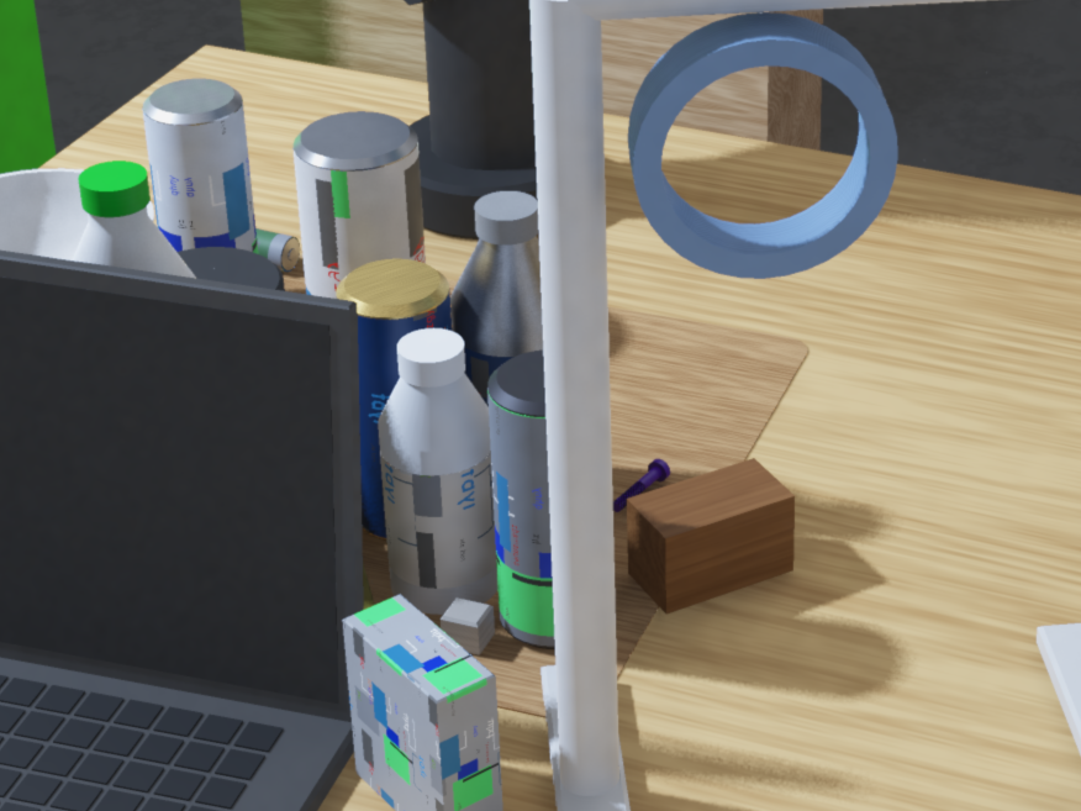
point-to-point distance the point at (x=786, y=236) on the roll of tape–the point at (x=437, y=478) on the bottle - 28.3 centimetres.
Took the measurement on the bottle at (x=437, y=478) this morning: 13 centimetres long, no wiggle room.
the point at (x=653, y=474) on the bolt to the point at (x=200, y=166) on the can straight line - 28.5 centimetres.
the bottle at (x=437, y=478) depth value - 110.3 centimetres.
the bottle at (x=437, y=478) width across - 4.7 centimetres.
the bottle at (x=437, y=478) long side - 13 centimetres.
